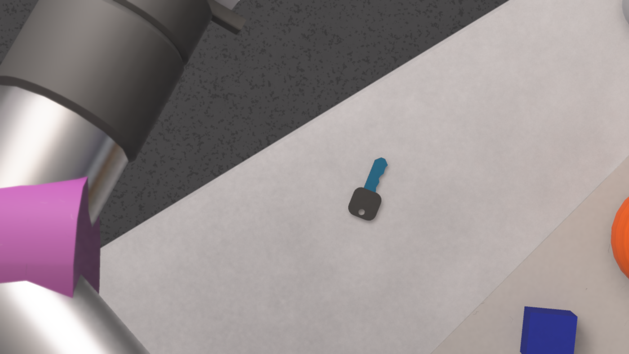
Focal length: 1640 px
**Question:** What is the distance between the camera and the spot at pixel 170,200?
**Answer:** That's 173.2 centimeters.

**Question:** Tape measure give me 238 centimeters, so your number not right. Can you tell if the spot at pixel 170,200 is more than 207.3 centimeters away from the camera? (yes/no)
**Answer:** Yes.

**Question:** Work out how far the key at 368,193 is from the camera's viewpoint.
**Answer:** That's 141.5 centimeters.

